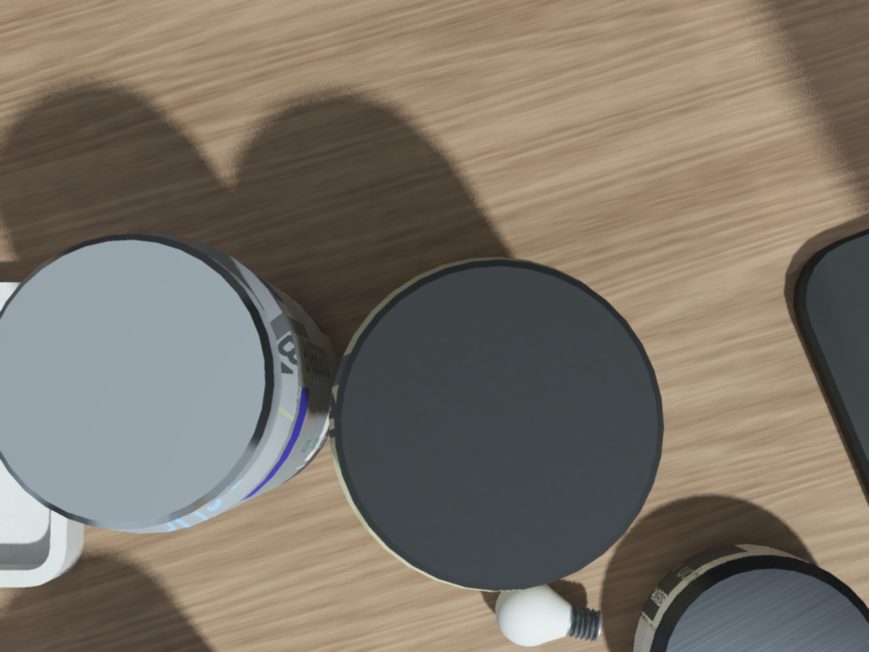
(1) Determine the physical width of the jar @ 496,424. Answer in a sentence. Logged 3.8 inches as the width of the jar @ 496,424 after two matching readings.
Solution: It's 3.8 inches.
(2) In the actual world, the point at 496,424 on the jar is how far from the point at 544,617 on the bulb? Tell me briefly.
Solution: Straight line: 6.3 inches.
